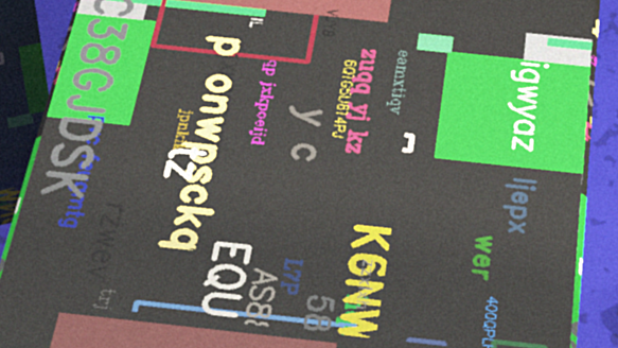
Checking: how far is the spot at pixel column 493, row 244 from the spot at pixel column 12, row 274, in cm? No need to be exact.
About 6 cm apart.
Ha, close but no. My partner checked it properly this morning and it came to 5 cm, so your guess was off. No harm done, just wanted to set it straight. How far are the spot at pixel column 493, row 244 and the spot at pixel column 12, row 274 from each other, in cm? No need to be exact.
Straight line: 5 cm.
